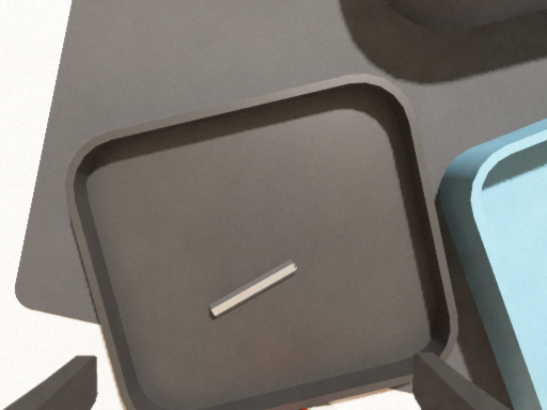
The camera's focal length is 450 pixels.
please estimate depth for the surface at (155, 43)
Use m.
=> approx. 0.221 m
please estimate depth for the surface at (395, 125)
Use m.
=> approx. 0.224 m
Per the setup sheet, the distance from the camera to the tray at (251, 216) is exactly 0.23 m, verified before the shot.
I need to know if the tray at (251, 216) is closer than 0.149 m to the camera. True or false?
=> false
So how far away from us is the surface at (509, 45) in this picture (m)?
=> approx. 0.229 m
